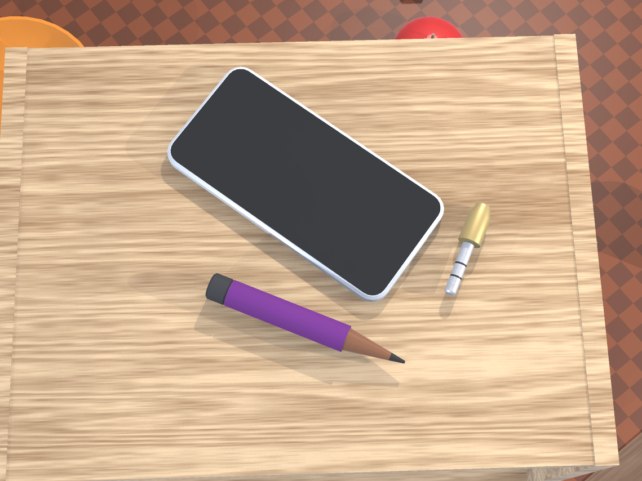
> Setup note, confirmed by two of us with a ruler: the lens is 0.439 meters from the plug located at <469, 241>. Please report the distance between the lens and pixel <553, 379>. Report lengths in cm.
Depth: 43 centimetres.
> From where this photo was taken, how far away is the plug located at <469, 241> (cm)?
That's given as 43.9 centimetres.
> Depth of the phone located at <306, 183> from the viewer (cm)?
That's 44.6 centimetres.
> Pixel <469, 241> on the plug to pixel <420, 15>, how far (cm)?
I get 40.2 centimetres.
